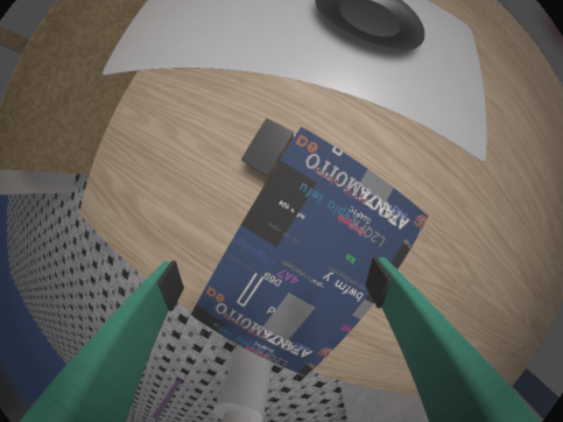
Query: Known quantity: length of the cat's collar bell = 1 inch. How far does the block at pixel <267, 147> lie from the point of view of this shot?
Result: 8.1 inches.
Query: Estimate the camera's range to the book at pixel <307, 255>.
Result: 7.8 inches.
